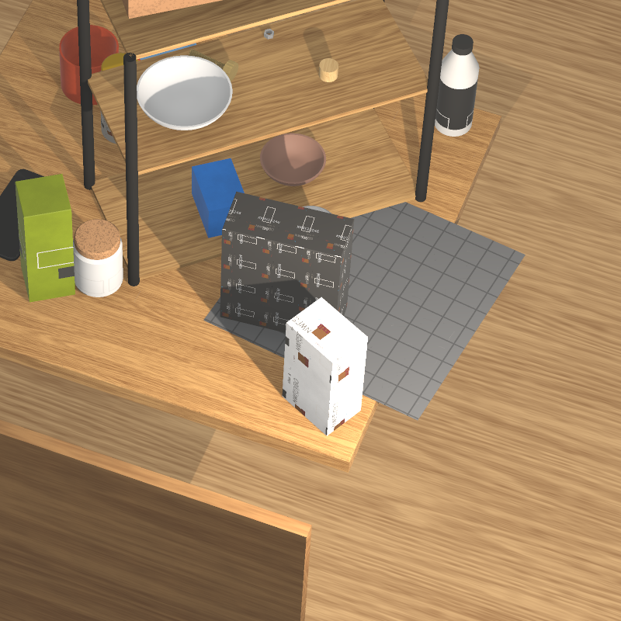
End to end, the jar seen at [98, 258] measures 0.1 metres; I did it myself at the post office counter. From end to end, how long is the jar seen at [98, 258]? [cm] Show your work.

Actual span = 10.0 cm (as stated)
Answer: 10.0 cm
